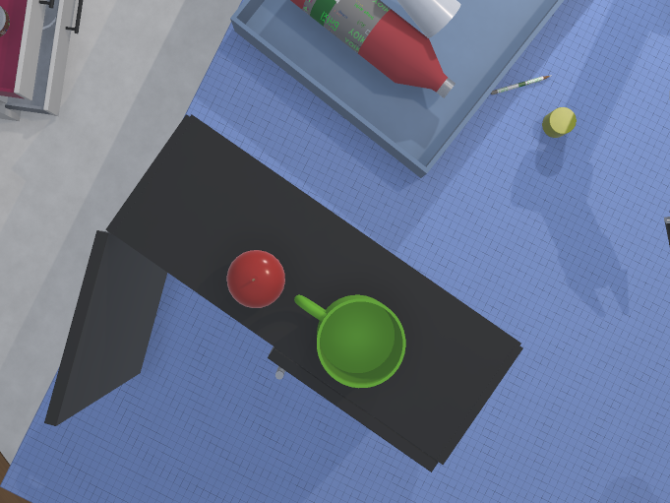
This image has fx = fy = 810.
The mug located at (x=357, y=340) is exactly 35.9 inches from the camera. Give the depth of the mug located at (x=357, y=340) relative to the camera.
35.9 inches
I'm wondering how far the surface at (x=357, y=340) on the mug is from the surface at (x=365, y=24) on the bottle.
23 inches
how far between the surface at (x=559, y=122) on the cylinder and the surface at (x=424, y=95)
8.8 inches
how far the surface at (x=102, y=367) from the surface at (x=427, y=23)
27.9 inches
